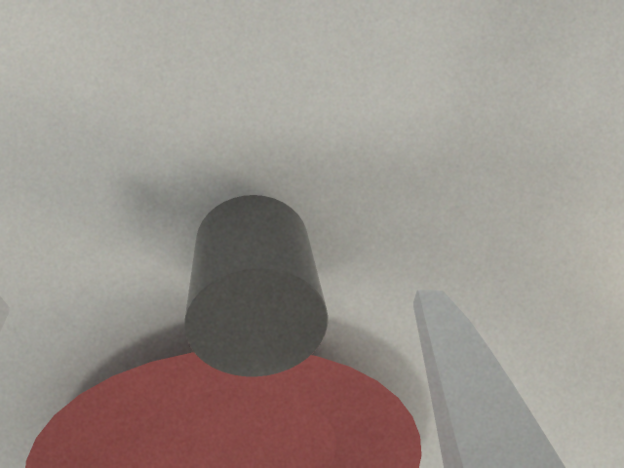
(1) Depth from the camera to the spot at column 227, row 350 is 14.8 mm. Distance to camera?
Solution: I think there's been a mix-up: it looks like 14.8cm, not 14.8 mm.
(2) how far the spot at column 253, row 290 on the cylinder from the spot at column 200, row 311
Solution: 1.8cm
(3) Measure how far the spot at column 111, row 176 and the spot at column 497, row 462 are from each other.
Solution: 14.4cm
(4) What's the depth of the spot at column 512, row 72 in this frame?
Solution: 16.3cm
